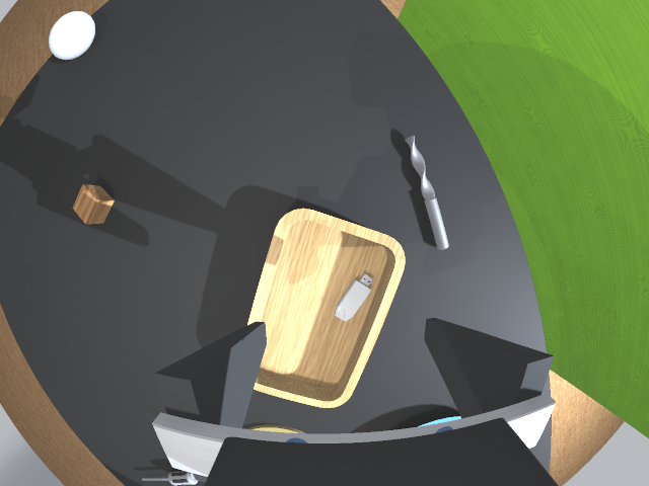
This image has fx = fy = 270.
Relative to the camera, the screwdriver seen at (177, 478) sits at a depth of 7.7 inches.
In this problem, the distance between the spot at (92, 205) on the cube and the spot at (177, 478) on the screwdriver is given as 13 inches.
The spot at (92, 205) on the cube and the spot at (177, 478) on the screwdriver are 13 inches apart.
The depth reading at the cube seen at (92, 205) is 6.8 inches.
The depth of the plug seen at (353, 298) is 8 inches.
